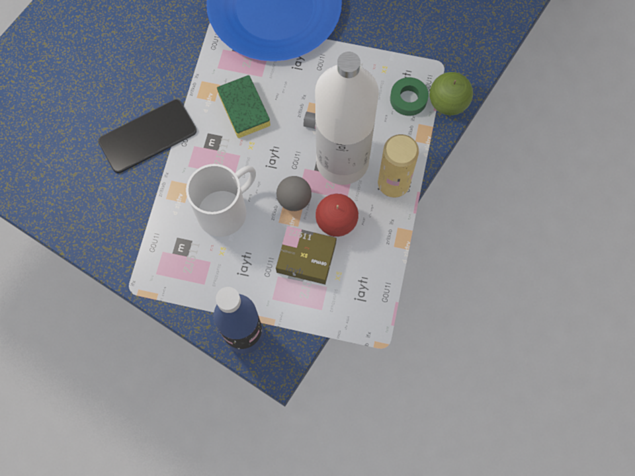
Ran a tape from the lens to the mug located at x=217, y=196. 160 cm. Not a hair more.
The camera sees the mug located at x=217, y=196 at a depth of 160 cm.
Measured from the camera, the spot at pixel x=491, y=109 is 269.1 cm away.
